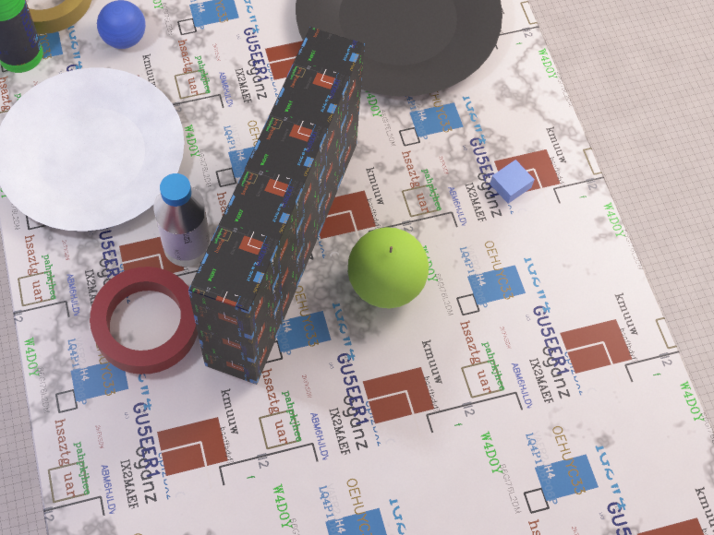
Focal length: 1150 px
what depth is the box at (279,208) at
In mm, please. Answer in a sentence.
I'd estimate 1038 mm.

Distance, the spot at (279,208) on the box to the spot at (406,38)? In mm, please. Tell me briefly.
roughly 403 mm

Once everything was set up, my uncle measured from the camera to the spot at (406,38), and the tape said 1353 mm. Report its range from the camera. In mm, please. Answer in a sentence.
It's 1353 mm away.

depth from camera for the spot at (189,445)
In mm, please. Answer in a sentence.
It's 1142 mm away.

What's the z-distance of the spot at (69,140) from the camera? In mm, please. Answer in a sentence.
The depth is 1276 mm.

